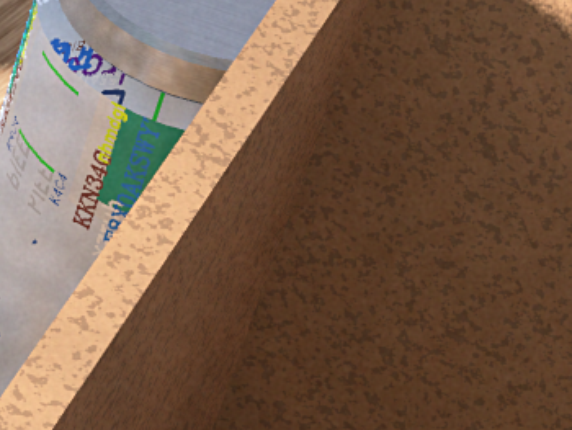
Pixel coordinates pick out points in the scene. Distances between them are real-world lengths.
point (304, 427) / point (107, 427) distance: 188 mm
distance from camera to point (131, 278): 784 mm
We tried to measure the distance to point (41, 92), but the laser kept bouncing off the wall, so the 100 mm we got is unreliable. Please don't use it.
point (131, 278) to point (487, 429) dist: 216 mm
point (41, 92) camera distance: 1006 mm
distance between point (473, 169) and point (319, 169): 39 mm
